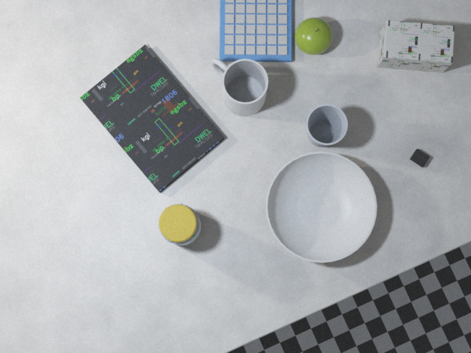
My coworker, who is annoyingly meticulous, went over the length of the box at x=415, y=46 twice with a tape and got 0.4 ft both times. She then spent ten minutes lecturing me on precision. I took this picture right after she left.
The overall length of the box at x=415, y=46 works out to 0.4 ft.
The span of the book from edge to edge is 0.5 ft.
